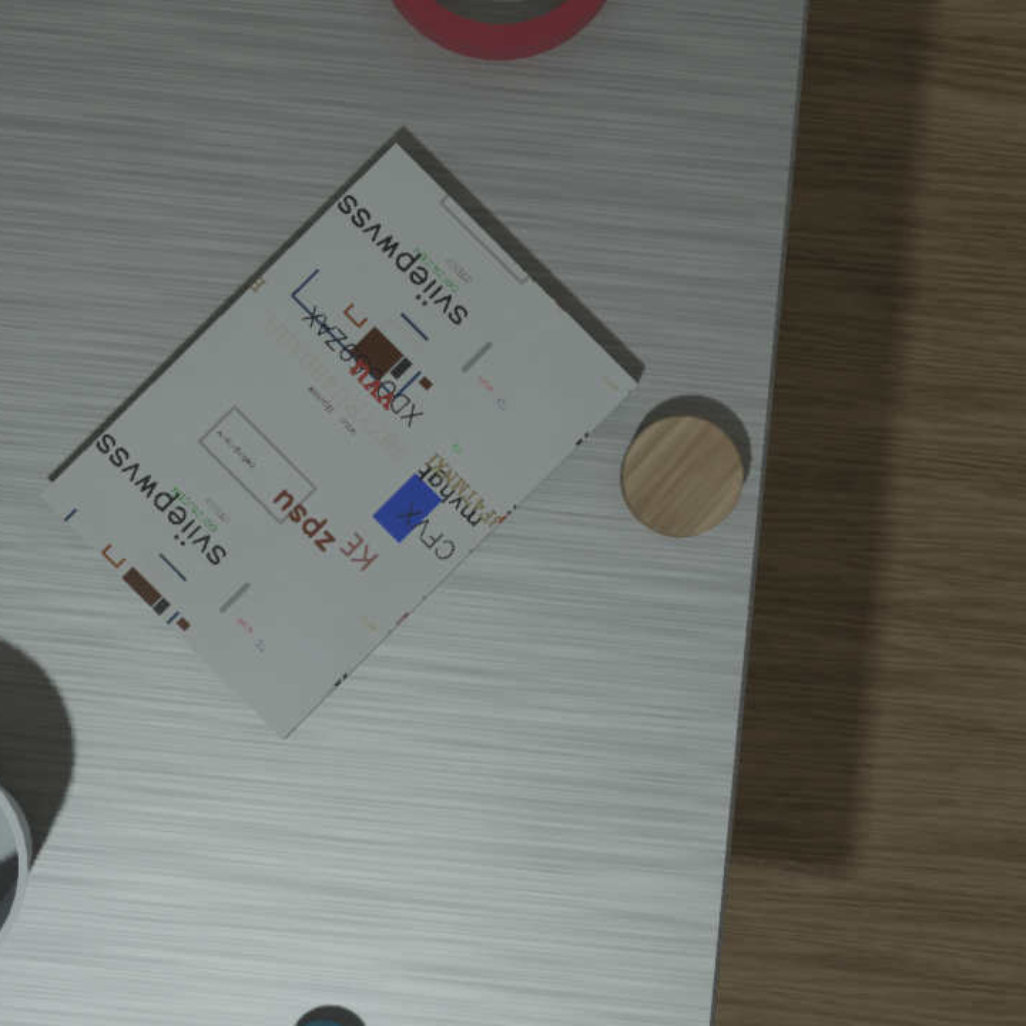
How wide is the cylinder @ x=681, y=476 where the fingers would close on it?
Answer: 4.4 centimetres
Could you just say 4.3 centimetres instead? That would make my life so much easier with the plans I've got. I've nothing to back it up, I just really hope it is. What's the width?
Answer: 4.4 centimetres
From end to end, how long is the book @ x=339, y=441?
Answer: 18.1 centimetres
